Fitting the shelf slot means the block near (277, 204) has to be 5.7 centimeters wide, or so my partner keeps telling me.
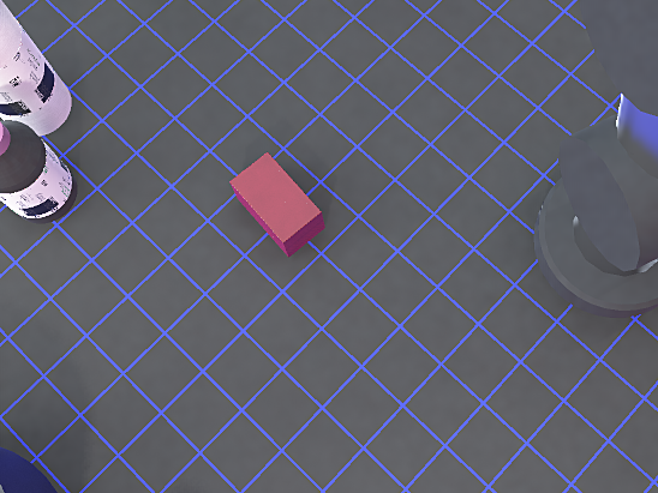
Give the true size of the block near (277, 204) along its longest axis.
7.7 centimeters.
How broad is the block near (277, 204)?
4.4 centimeters.
